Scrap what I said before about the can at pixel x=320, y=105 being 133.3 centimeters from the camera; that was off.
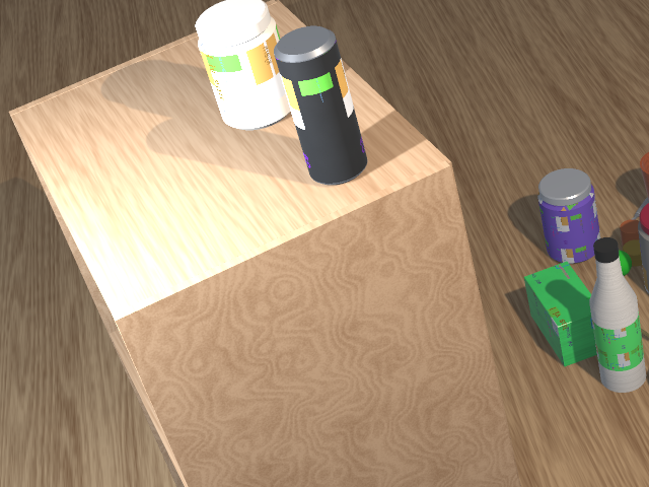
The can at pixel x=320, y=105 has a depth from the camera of 110.9 centimeters.
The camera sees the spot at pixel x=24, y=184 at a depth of 255 centimeters.
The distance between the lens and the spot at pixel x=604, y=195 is 210.8 centimeters.
